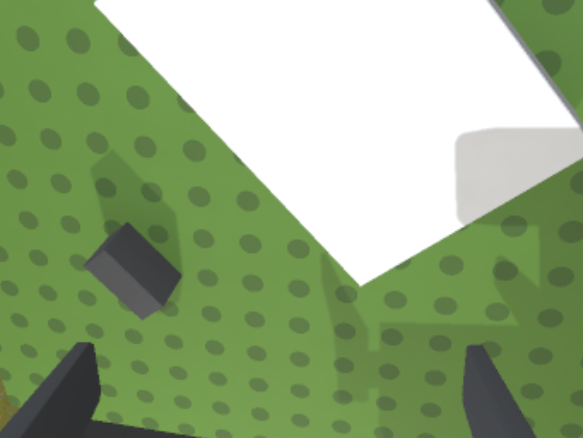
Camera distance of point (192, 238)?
approx. 49.3 cm
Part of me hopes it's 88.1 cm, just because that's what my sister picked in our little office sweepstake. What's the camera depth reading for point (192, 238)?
approx. 49.3 cm
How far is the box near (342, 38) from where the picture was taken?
approx. 32 cm
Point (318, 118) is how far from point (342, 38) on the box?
approx. 5 cm
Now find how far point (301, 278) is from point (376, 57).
approx. 22.1 cm
